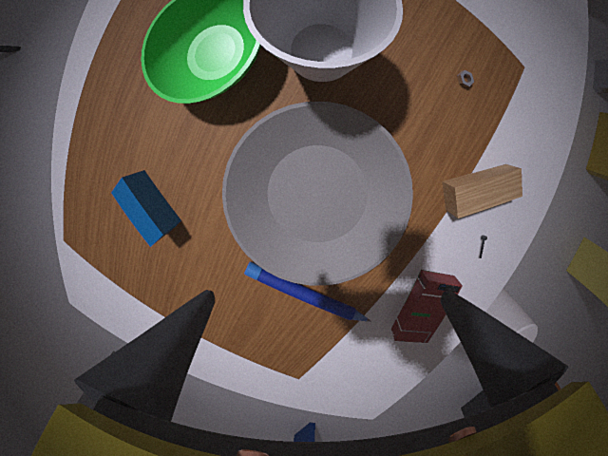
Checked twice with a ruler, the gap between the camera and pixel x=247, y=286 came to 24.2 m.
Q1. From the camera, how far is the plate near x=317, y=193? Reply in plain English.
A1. Roughly 19.8 centimetres.

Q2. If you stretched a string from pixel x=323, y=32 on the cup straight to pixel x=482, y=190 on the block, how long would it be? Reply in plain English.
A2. About 18 centimetres apart.

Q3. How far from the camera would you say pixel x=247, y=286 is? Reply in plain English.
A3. Roughly 24.2 centimetres. The 24.2 m figure must have the wrong number or unit.

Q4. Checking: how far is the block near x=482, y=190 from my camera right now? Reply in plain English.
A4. The block near x=482, y=190 sits about 16.8 centimetres away.

